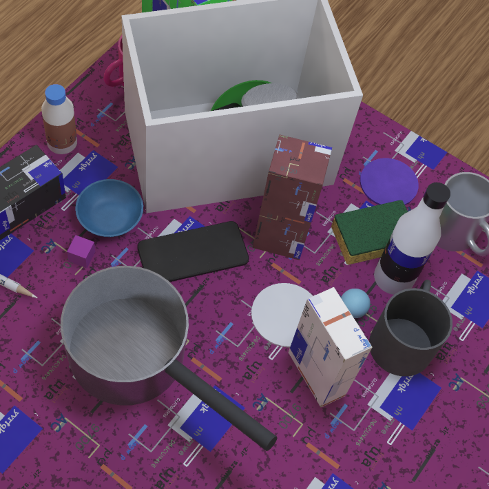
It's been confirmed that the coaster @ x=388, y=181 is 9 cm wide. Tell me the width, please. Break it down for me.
Real size ≈ 9.0 cm (your figure)
Answer: 9.0 cm
